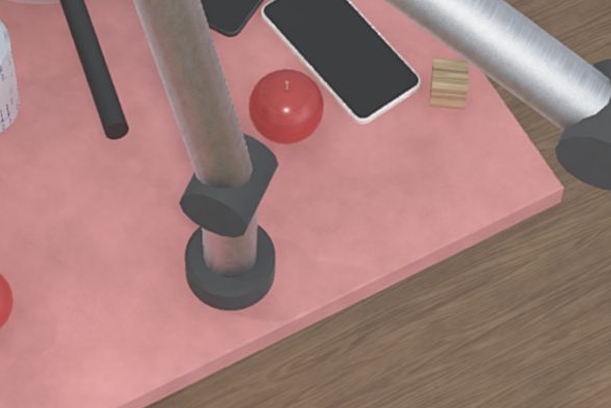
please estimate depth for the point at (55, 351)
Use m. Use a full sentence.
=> The point at (55, 351) has a depth from the camera of 1.94m.
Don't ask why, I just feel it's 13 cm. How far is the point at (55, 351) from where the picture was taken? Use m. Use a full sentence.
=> The camera is separated from the point at (55, 351) by 1.94m.
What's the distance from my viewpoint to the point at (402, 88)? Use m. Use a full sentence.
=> The camera sees the point at (402, 88) at a depth of 2.06m.
